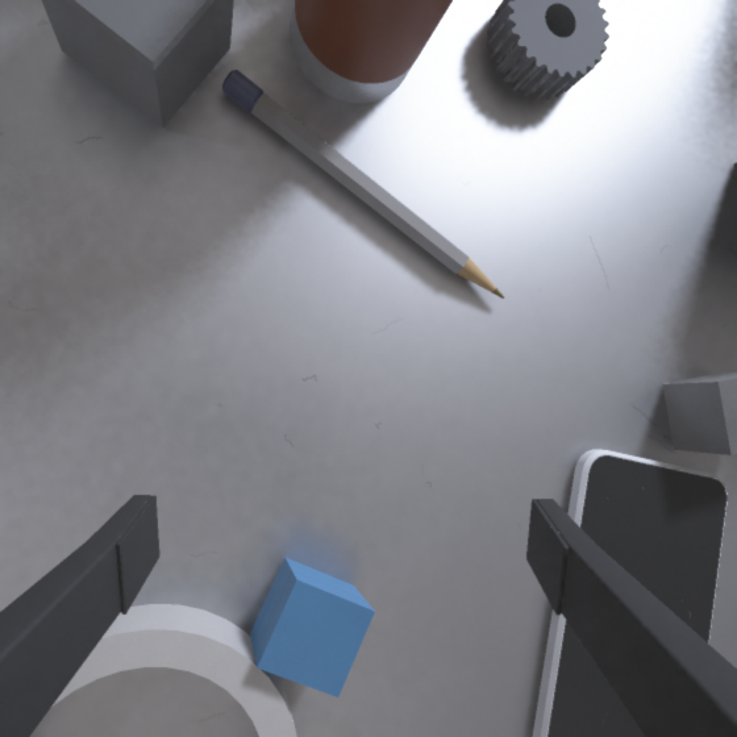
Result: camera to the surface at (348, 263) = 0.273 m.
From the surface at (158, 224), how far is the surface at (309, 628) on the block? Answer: 0.176 m
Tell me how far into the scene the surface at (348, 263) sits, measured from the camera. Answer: 0.273 m
